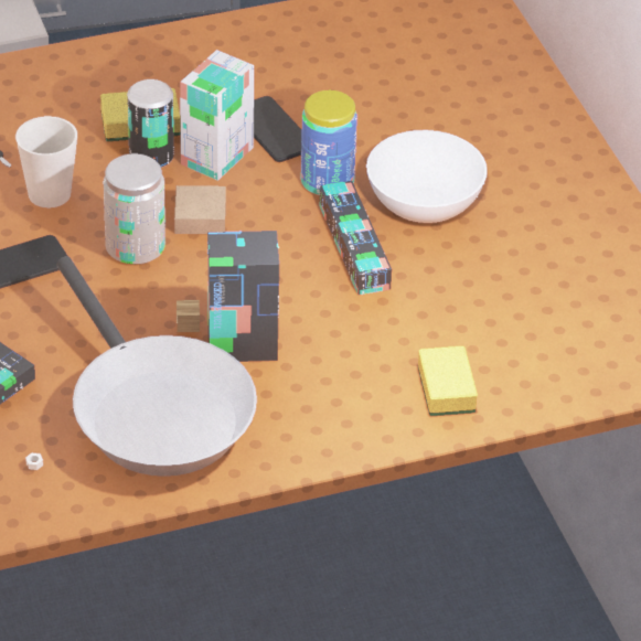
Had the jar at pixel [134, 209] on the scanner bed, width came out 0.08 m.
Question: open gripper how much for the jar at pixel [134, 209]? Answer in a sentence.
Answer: Edge to edge, the jar at pixel [134, 209] spans 0.08 m.

